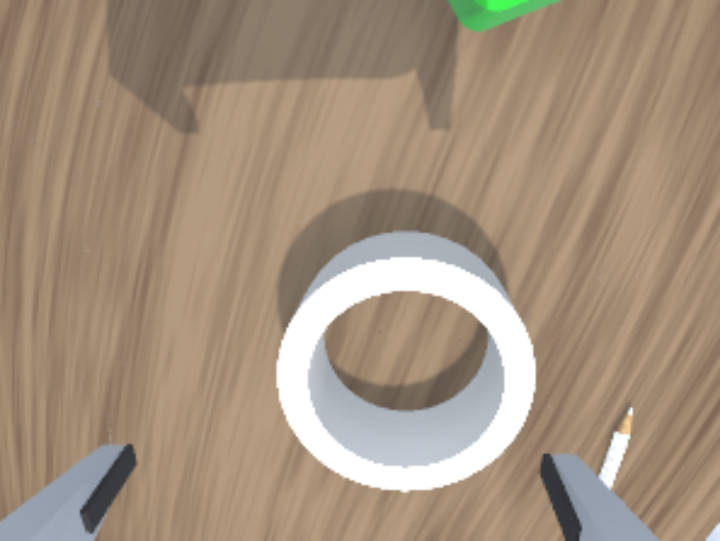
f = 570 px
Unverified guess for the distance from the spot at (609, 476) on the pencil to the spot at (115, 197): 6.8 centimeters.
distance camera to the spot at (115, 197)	24.9 centimeters
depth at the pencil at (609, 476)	25.9 centimeters
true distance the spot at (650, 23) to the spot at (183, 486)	33.1 centimeters
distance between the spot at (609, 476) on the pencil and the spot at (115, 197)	28.2 centimeters
